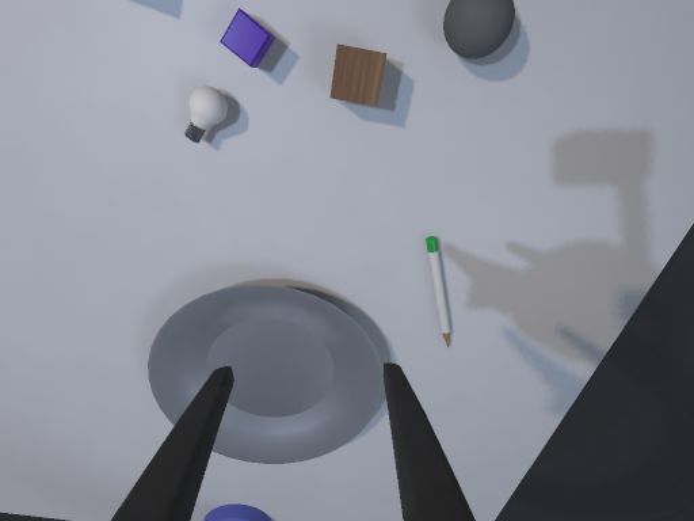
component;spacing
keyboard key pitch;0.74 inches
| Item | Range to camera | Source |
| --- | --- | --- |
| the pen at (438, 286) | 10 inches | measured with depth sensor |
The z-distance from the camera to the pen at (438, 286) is 10 inches.
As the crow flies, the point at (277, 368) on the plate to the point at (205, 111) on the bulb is 7 inches.
